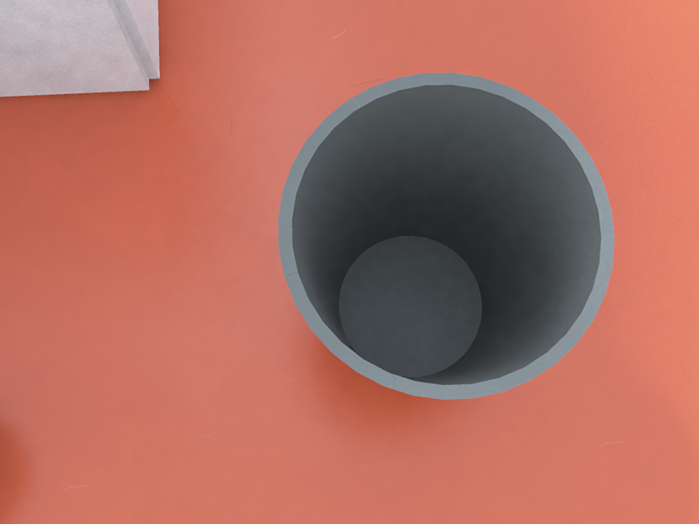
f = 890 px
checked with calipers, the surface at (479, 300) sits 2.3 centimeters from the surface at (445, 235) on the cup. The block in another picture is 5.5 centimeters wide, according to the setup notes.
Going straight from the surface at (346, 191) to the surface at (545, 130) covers 5.5 centimeters.
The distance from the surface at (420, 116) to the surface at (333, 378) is 9.8 centimeters.
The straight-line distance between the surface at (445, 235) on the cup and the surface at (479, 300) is 2.3 centimeters.
